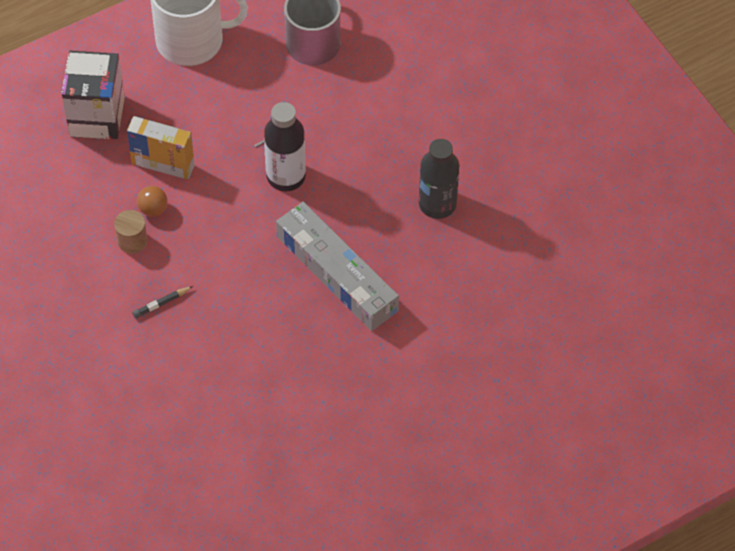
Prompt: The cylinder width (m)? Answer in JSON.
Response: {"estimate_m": 0.04}

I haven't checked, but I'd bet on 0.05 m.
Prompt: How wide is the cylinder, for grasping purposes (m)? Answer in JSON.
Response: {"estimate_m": 0.04}

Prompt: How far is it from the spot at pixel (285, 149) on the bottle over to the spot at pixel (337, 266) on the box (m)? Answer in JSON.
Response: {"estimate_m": 0.16}

